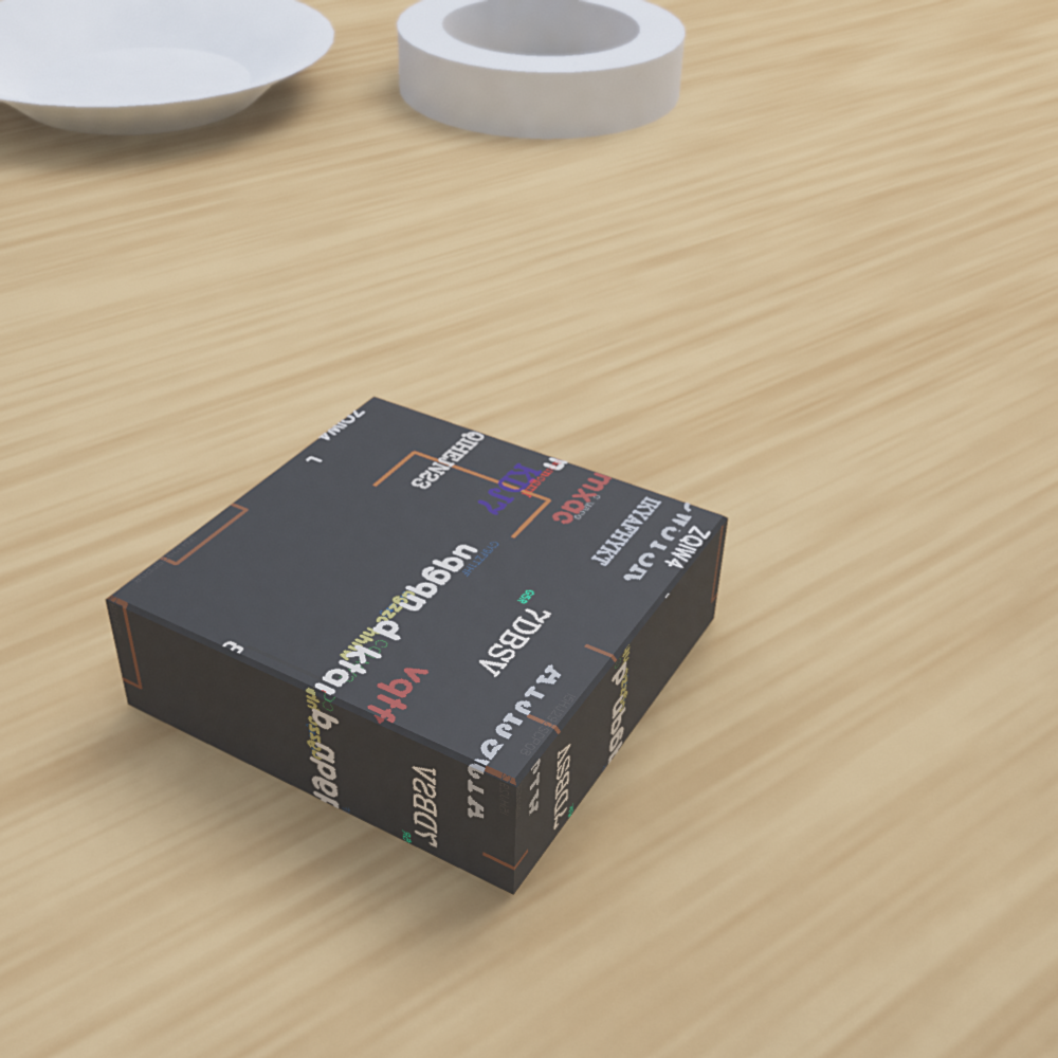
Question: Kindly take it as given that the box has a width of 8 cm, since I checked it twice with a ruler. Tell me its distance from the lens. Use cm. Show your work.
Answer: True size = 8.0 cm (as stated)
Opposite edges: (223, 510), (642, 717)
Apparent size = √((642 − 223)² + (717 − 510)²) = 467 px
Focal length ≈ 1330 px
Depth = focal length × true size / apparent size = 1330 × 8.0 / 467 = 22.8 cm
